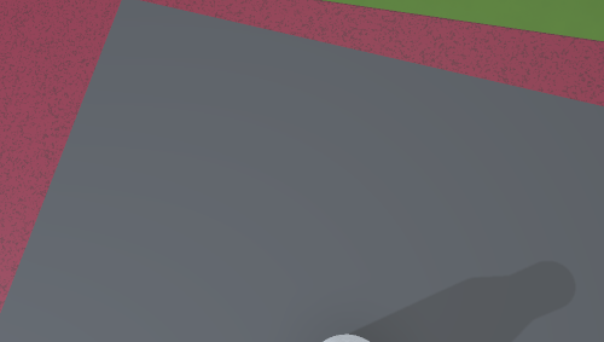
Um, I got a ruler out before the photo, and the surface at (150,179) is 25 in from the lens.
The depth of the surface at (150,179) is 25 in.
